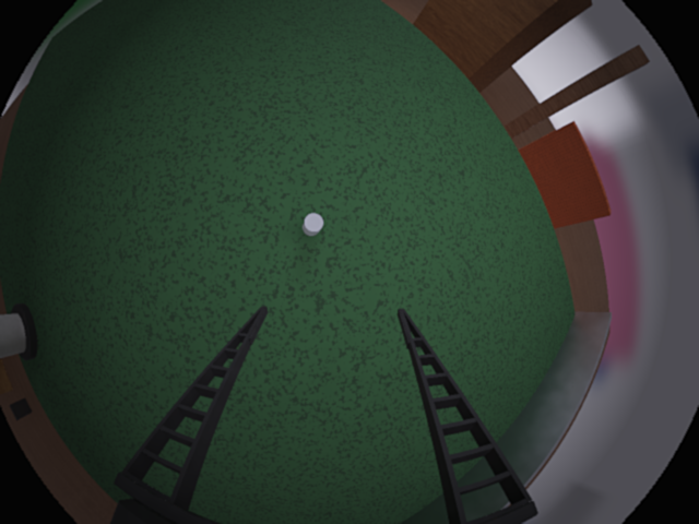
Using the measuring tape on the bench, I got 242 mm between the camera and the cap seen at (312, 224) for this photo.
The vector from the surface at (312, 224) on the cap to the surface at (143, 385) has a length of 296 mm.
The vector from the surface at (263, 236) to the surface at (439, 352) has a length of 275 mm.
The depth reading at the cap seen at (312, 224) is 242 mm.
